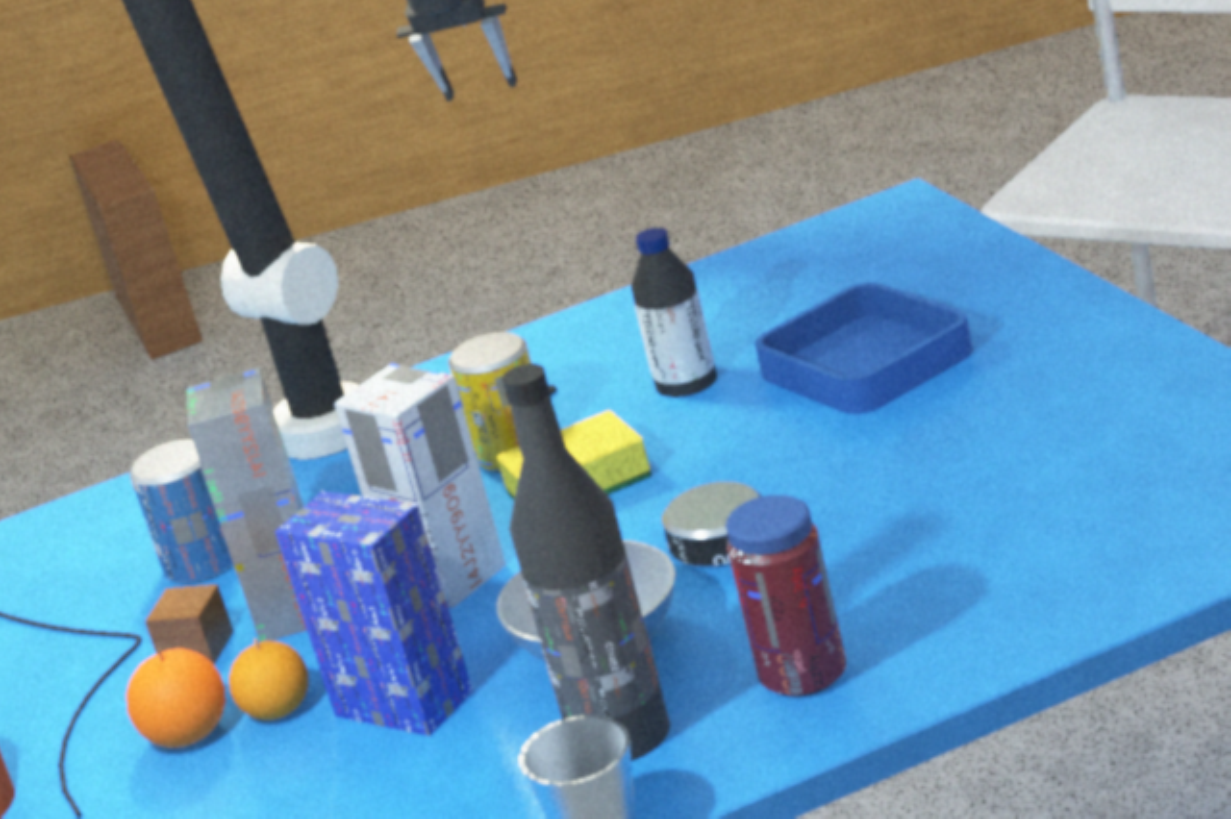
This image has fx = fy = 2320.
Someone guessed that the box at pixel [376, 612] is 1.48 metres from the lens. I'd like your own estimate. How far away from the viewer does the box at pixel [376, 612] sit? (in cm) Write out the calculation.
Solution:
Real span ≈ 19.0 cm
Edges: (339, 495), (415, 733)
Span in pixels = √((415 - 339)² + (733 - 495)²) = 250 px
Distance from the camera = focal length · real span / span in pixels = 2320 · 19.0 / 250 = 176.3 cm
